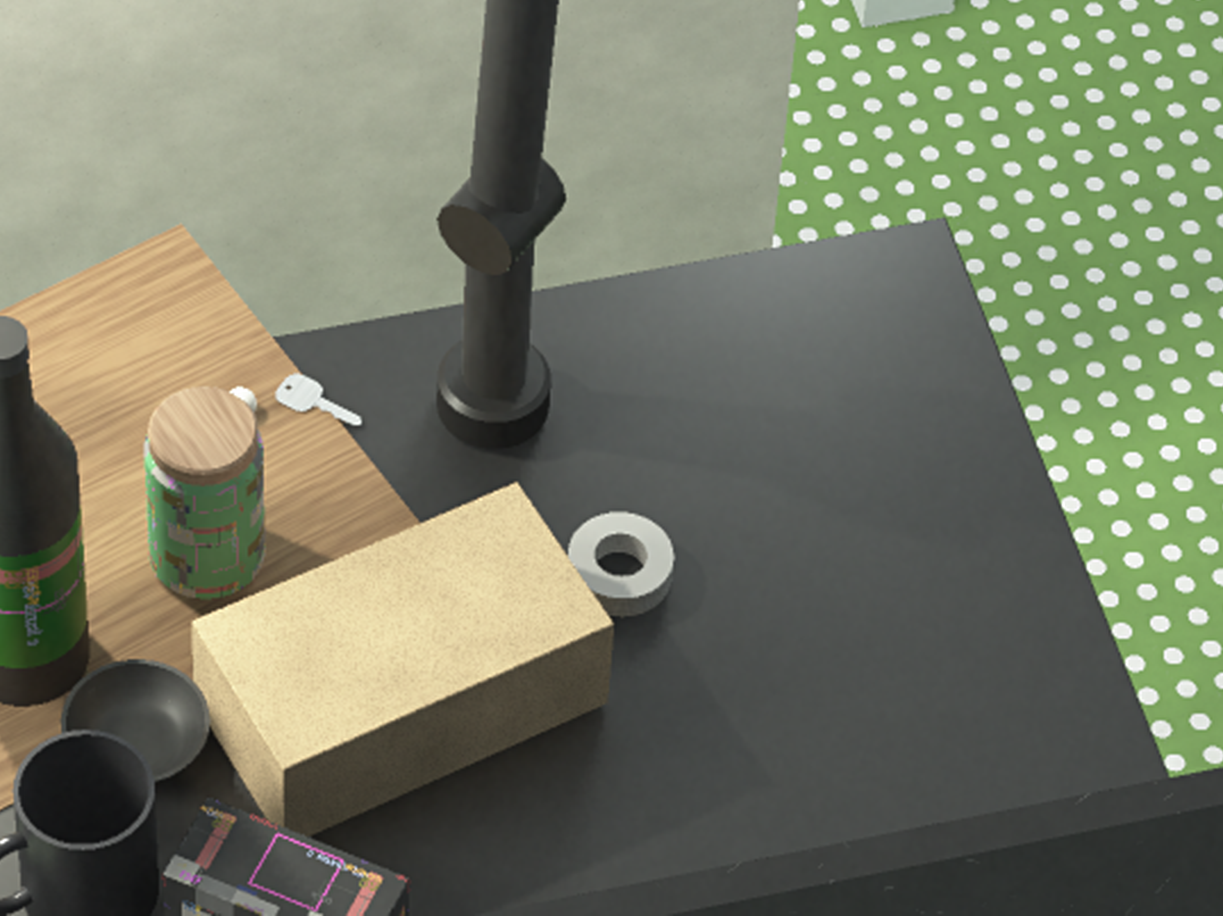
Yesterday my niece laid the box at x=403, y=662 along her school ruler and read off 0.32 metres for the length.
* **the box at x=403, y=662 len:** 0.32 metres
